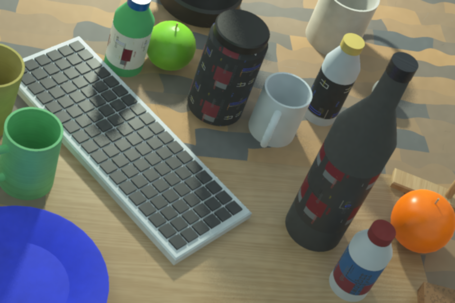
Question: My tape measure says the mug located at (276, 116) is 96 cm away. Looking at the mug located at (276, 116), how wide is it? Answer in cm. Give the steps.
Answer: Depth = 96.0 cm, as given
Edge pixels: (257, 101), (301, 120)
Span in pixels = sqrt((301 - 257)**2 + (120 - 101)**2) = 48 px
Focal length ~ 950 px
Real span = depth * span in pixels / focal length = 96.0 * 48 / 950 = 4.9 cm
